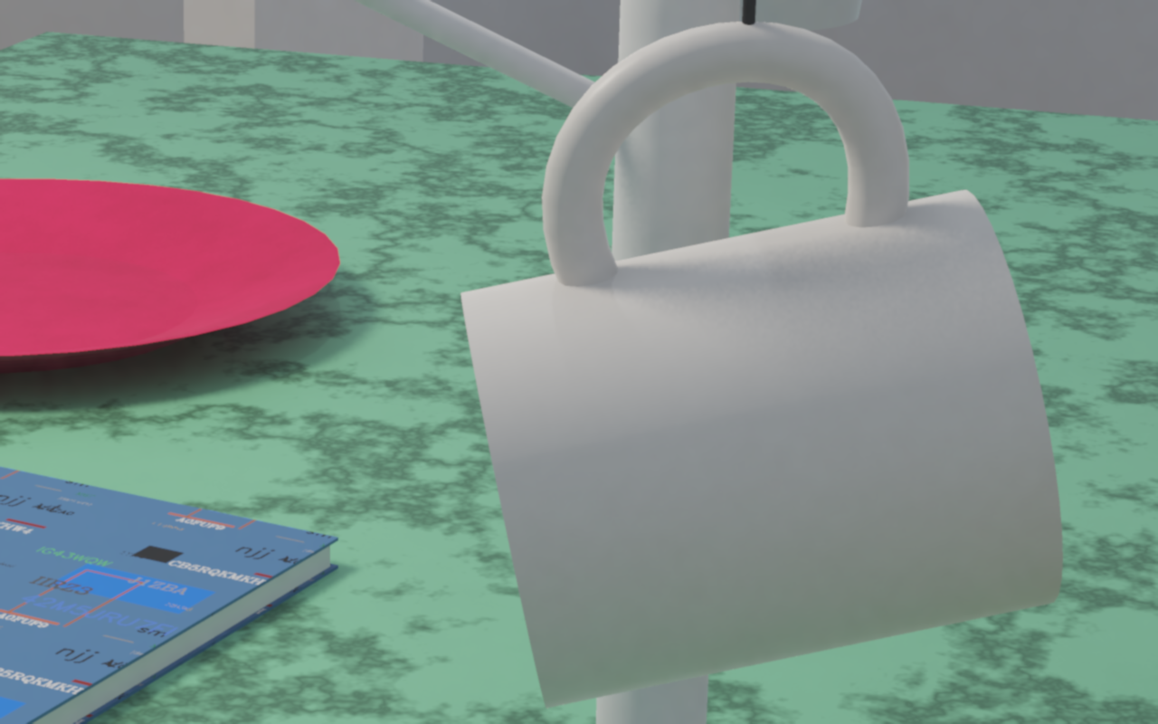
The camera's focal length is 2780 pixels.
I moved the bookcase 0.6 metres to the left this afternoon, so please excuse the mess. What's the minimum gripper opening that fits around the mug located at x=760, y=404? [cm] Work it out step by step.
Distance ~ 43.7 cm
Opposite edges: (480, 397), (1013, 286)
Apparent span = sqrt((1013 - 480)**2 + (397 - 286)**2) = 544 px
Physical span = distance * apparent span / focal length = 43.7 * 544 / 2780 = 8.6 cm
